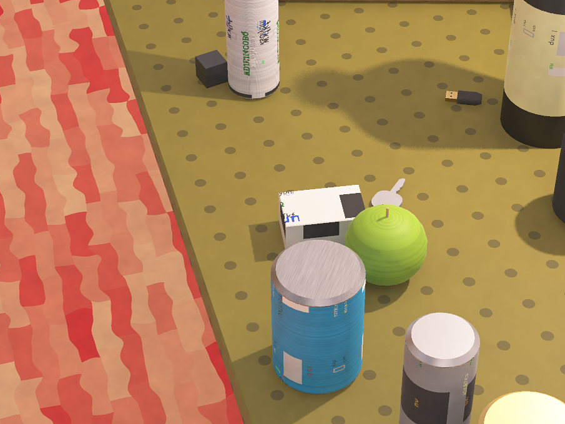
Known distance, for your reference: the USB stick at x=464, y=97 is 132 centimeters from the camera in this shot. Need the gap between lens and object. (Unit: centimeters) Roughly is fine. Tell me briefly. Based on your figure, 132 centimeters.
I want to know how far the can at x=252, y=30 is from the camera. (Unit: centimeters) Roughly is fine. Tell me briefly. It's 128 centimeters away.
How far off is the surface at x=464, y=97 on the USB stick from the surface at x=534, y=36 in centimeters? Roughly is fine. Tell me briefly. I get 13 centimeters.
